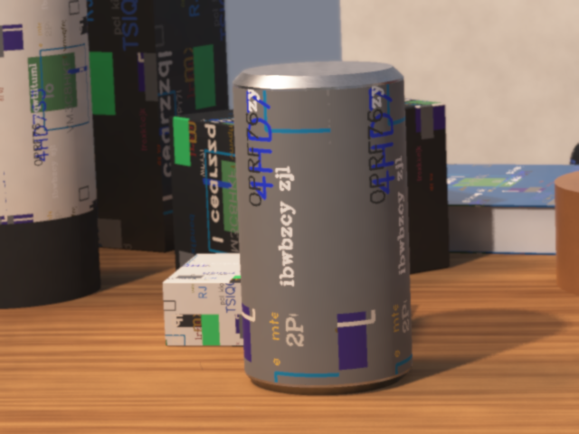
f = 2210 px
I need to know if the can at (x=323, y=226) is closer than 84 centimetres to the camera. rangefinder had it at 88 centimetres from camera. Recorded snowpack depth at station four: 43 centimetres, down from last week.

nope

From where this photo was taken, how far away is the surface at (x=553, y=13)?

228 centimetres

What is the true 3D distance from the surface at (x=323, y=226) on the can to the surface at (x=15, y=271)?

26 centimetres

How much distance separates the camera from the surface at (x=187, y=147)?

112 centimetres

